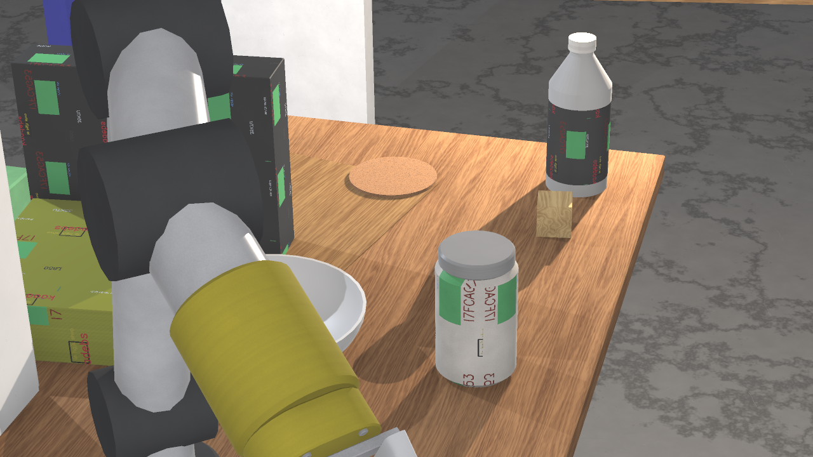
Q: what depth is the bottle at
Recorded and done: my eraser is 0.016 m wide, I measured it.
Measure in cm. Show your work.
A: Physical size ≈ 6.8 cm
Edges: (547, 113), (609, 116)
Size in the image = √((609 - 547)² + (116 - 113)²) = 62 px
Focal length ≈ 1530 px
Depth = focal length × physical size / size in the image = 1530 × 6.8 / 62 = 167.8 cm
